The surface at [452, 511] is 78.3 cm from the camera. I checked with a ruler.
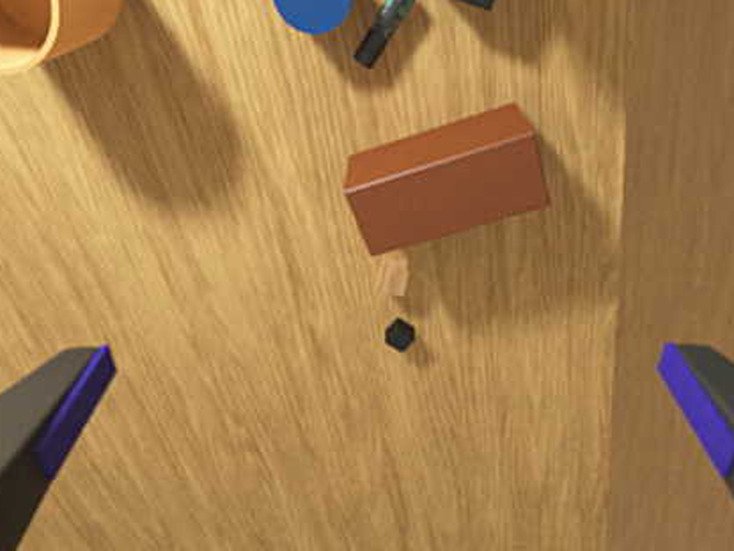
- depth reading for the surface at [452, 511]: 78.3 cm
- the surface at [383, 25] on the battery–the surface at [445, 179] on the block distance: 12.8 cm
